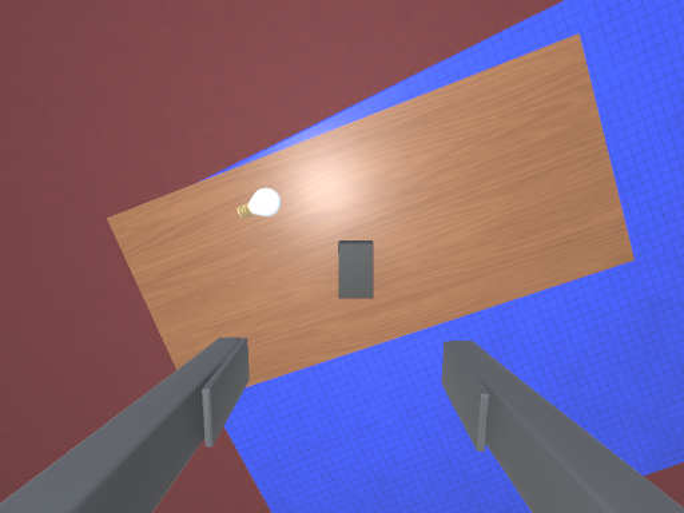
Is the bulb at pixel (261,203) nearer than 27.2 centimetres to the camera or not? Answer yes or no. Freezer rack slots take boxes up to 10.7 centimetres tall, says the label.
no

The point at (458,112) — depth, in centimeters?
The distance from the camera to the point at (458,112) is 37.2 centimetres.

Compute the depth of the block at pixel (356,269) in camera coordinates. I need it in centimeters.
Along the camera's viewing axis, the block at pixel (356,269) is 37.4 centimetres out.

